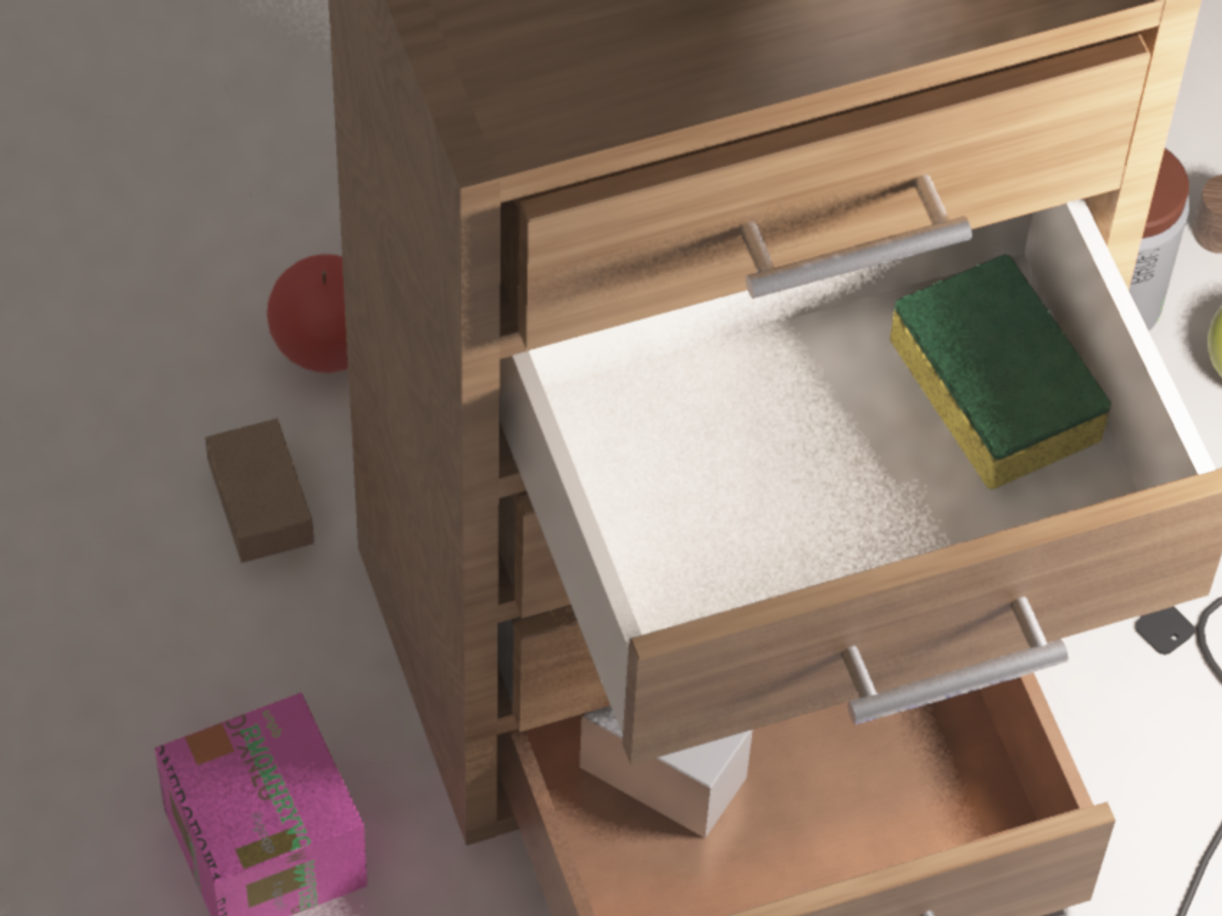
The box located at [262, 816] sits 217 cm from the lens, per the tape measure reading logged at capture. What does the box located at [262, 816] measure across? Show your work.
Depth ≈ 217.0 cm (from the question)
Endpoints: (181, 847), (344, 784)
Span in the image = √((344 - 181)² + (847 - 784)²) = 175 px
Focal length ≈ 3980 px
True span = depth × span in the image / focal length = 217.0 × 175 / 3980 = 9.5 cm
